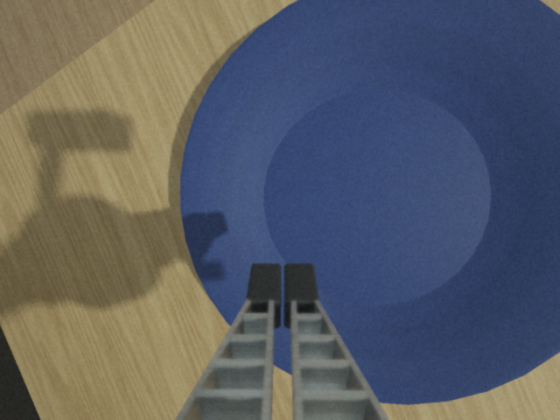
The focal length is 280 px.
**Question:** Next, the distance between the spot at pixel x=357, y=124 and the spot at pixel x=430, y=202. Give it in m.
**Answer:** 0.06 metres

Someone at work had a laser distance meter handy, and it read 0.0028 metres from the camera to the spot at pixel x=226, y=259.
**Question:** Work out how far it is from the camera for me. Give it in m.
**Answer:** 0.0028 metres can't be right. It looks like about 0.178 metres.

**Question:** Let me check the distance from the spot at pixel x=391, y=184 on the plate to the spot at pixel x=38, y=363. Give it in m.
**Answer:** 0.338 metres

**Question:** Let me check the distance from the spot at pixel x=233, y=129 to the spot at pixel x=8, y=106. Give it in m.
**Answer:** 1.693 metres

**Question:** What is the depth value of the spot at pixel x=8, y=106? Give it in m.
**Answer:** 1.274 metres

